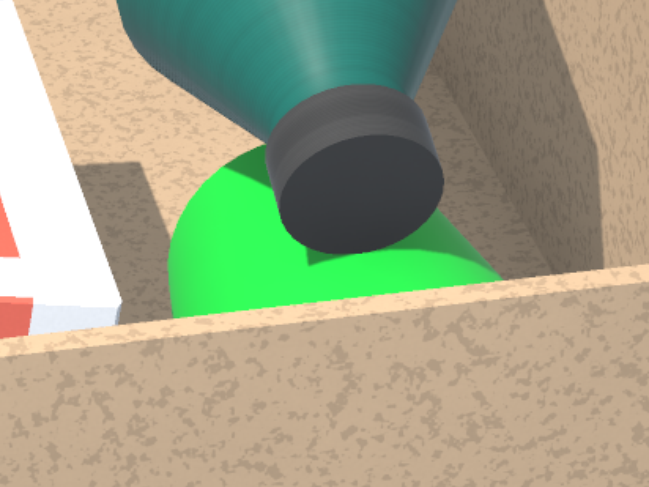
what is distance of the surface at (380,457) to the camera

Approx. 56 centimeters.

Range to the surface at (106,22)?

Approx. 89.4 centimeters.

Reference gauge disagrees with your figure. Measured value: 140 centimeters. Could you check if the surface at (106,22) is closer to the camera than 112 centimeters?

No.

